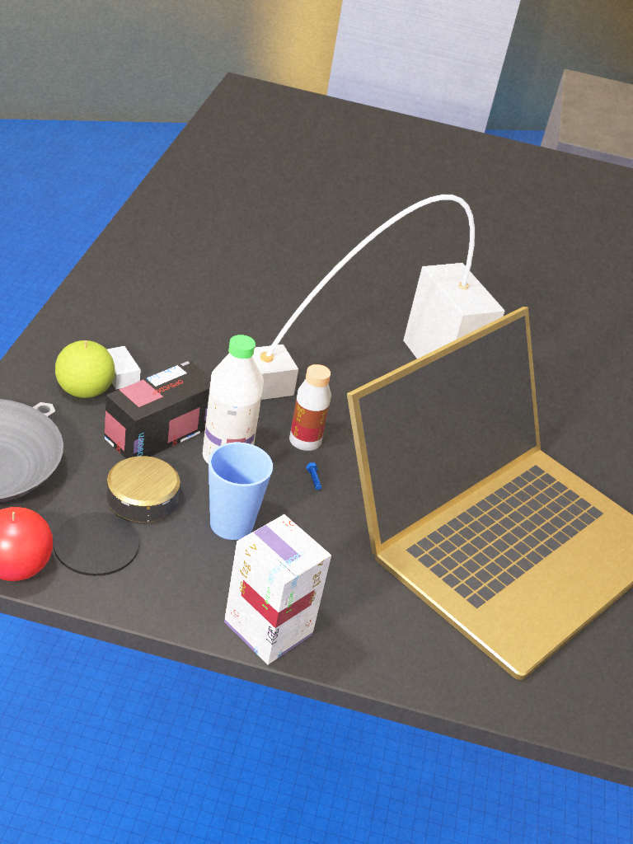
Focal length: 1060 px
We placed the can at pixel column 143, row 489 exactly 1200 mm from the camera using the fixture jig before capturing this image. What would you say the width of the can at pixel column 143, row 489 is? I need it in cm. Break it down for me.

Depth = 120.0 cm (as stated)
Endpoints: (107, 485), (178, 492)
Apparent size = √((178 - 107)² + (492 - 485)²) = 71 px
Physical size = depth · apparent size / focal length = 120.0 · 71 / 1060 = 8.0 cm
